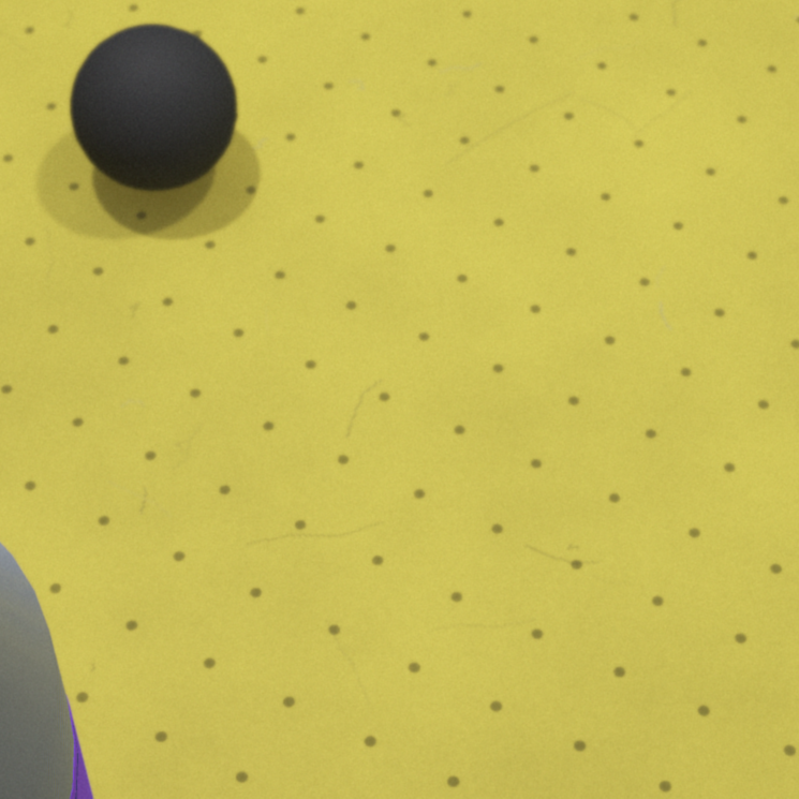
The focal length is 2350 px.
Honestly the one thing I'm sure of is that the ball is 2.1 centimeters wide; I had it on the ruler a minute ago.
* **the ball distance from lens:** 29.1 centimeters.
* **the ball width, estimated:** 2.1 centimeters.
